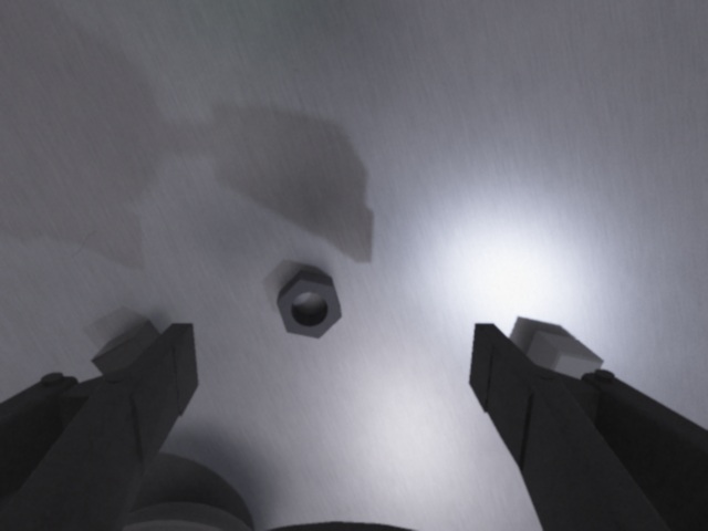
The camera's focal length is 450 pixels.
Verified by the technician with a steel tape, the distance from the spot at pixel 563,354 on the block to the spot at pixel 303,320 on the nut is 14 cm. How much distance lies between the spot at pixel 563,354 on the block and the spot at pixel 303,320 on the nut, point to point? 14 cm
